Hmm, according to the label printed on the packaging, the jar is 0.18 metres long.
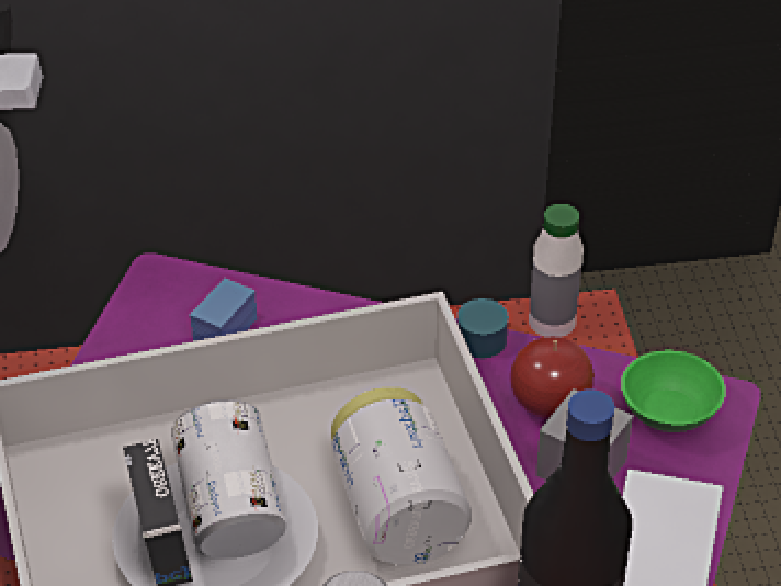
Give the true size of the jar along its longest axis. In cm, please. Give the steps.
Actual size ≈ 18.0 cm, as given
No estimate is needed, so the answer is 18.0 cm.
